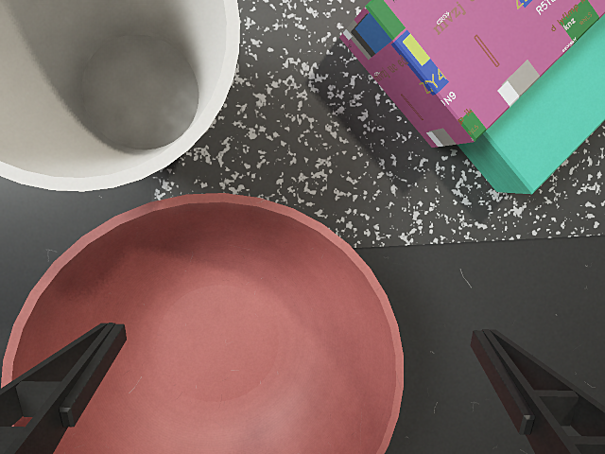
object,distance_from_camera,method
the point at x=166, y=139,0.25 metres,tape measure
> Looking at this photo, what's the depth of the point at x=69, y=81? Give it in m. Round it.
about 0.23 metres
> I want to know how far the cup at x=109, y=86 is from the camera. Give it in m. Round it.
about 0.24 metres
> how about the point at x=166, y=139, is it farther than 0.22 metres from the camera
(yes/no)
yes
